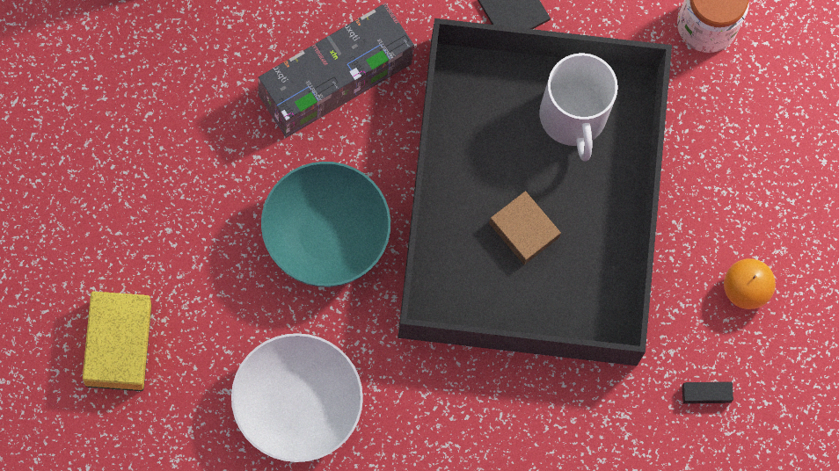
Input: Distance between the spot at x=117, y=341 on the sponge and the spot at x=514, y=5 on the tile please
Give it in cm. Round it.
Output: ~68 cm
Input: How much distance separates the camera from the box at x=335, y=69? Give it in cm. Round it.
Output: ~322 cm
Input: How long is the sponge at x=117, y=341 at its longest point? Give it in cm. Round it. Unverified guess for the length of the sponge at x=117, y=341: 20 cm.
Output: ~12 cm
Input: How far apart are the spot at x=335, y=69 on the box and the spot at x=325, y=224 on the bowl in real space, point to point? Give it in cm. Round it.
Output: ~20 cm
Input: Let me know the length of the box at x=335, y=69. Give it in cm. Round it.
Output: ~20 cm
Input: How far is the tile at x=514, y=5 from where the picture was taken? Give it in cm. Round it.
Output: ~331 cm
